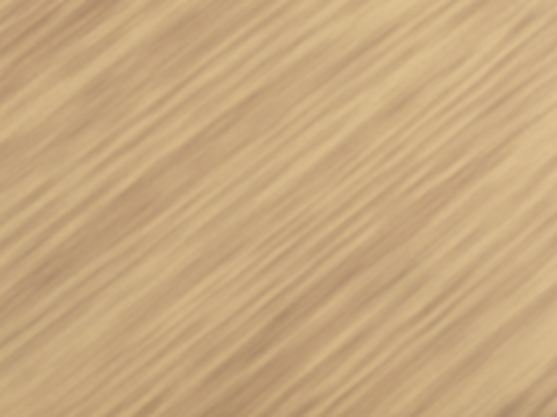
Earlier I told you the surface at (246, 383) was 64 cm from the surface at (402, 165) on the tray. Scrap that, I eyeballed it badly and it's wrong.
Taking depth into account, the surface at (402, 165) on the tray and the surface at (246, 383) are 4.1 cm apart.
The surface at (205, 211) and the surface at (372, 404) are 3.8 cm apart.
